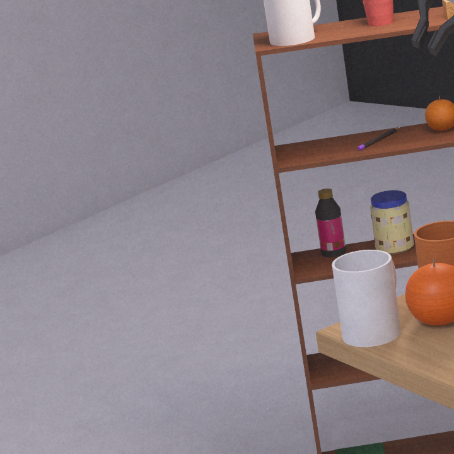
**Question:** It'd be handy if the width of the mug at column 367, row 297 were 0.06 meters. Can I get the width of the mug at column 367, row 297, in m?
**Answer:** 0.07 meters

